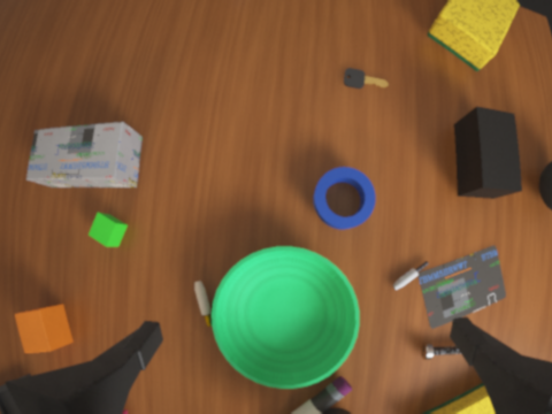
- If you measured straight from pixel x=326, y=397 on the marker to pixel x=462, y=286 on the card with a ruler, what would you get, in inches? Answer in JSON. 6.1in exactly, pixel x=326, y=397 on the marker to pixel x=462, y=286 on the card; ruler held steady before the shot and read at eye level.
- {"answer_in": 6.1}
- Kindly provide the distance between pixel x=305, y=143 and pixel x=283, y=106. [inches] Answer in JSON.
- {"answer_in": 1.6}
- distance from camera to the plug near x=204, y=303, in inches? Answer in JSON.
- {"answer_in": 10.6}
